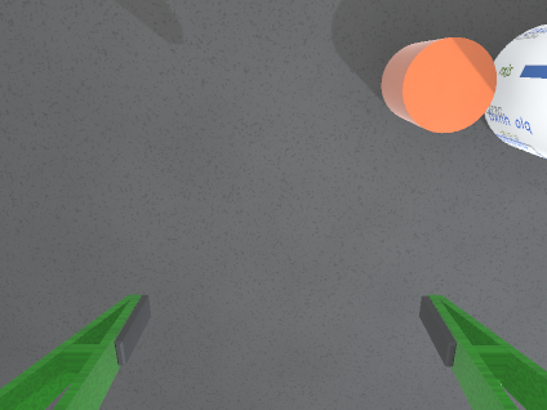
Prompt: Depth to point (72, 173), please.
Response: 0.238 metres

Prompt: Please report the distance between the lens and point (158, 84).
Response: 0.219 metres

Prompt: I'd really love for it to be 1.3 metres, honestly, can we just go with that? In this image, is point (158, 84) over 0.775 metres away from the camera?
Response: No

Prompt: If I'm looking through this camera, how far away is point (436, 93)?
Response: 0.176 metres

